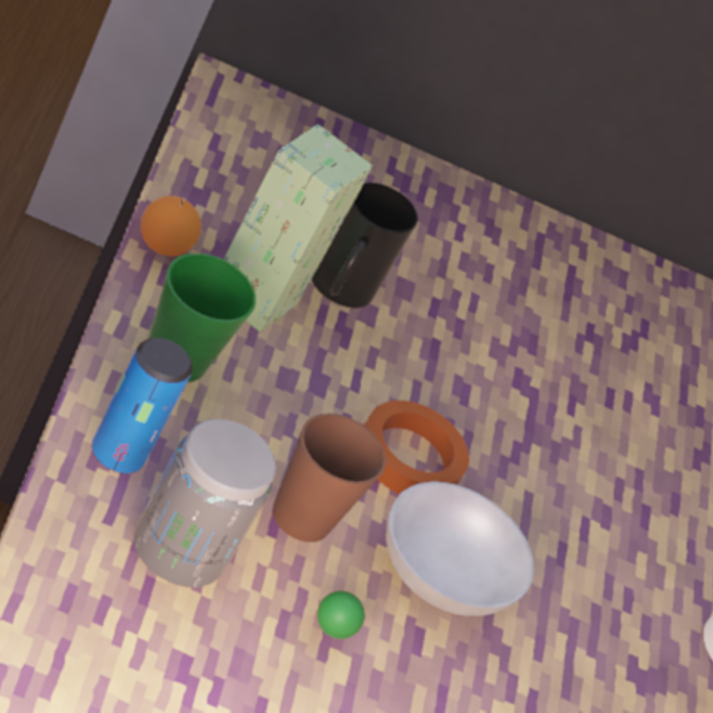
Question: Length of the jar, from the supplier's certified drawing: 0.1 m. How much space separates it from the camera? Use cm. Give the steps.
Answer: True size ≈ 10.0 cm, as given
Edge pixels: (165, 580), (246, 426)
Size in pixels = √((246 - 165)² + (580 - 426)²) = 174 px
Focal length ≈ 2140 px
Distance = focal length · true size / size in pixels = 2140 · 10.0 / 174 = 123.0 cm
